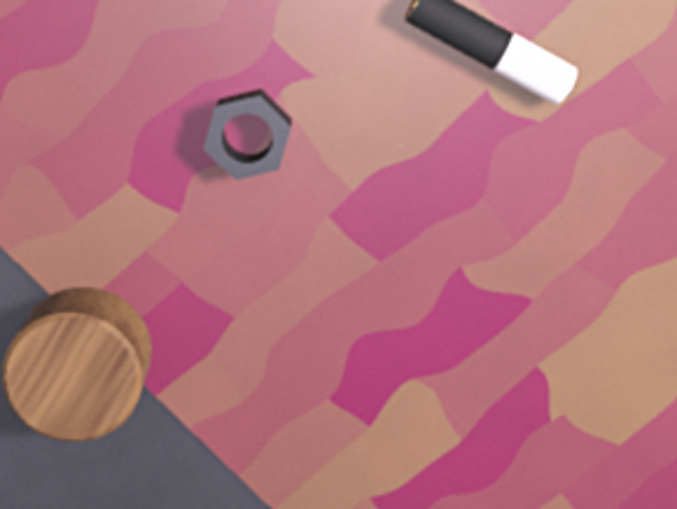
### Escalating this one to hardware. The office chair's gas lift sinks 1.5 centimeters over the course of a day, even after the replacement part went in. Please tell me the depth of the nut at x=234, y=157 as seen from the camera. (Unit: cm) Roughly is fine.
About 35 centimeters

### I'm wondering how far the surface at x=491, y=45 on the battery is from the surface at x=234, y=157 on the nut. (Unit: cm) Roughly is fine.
About 7 centimeters

